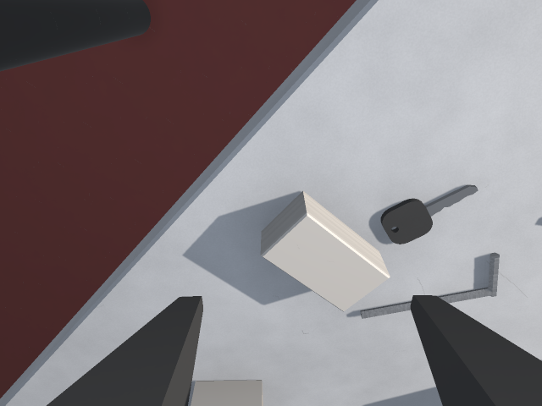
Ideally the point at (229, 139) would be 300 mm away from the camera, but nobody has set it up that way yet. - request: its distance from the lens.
1019 mm
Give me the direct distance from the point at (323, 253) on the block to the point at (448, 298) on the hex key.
96 mm
